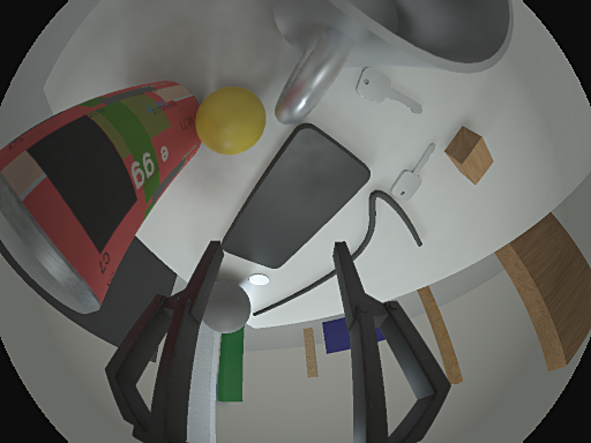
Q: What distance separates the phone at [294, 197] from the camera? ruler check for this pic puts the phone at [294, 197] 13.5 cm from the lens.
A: 13.5 cm
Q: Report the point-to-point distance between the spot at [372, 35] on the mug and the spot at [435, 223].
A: 20.6 cm
